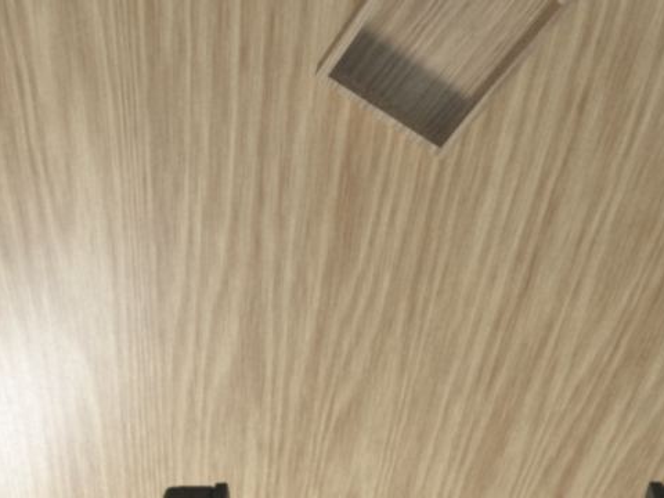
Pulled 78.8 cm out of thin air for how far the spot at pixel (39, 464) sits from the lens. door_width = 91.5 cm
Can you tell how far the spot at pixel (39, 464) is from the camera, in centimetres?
61 cm
